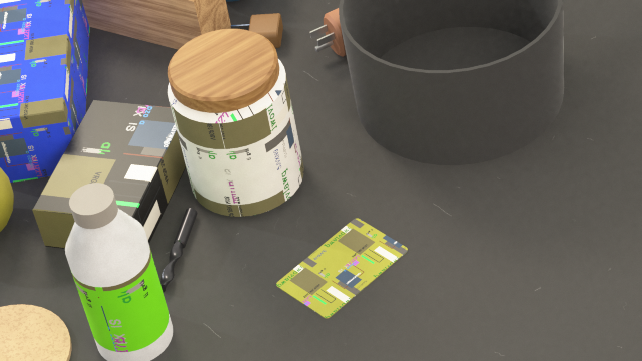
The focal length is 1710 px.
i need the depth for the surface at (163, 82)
The distance between the lens and the surface at (163, 82) is 1417 mm.
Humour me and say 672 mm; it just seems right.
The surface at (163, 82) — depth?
The surface at (163, 82) sits 1417 mm from the camera.
